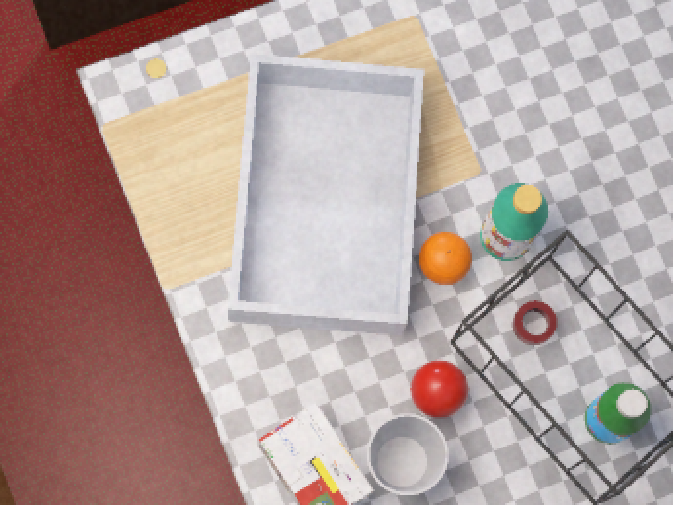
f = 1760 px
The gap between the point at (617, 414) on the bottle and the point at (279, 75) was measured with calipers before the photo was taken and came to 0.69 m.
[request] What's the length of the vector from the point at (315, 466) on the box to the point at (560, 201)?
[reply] 0.55 m
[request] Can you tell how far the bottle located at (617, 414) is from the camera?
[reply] 2.37 m
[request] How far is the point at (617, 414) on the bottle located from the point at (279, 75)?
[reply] 0.69 m
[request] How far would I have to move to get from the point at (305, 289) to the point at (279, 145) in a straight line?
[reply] 0.22 m
